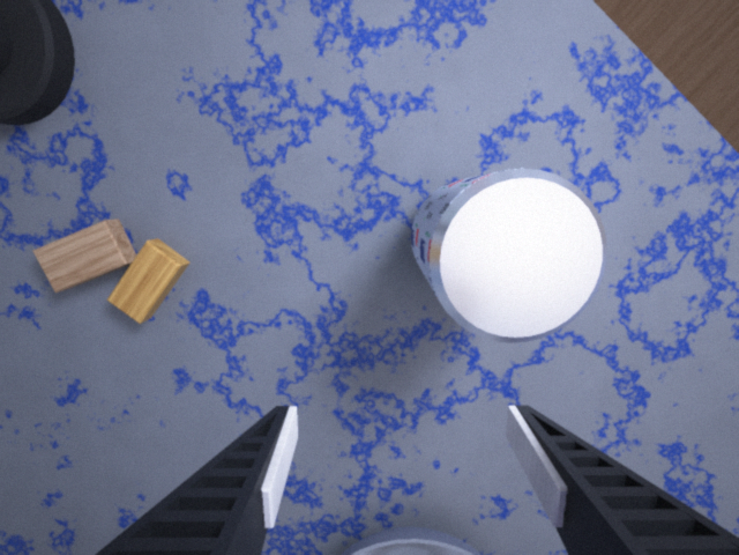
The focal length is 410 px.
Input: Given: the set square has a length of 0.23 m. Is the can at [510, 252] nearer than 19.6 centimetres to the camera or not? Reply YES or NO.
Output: YES.
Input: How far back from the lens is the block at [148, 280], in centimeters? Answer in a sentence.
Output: I'd say 27.1 centimetres.
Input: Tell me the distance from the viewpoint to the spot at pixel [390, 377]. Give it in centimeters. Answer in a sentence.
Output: The camera is 29.8 centimetres from the spot at pixel [390, 377].
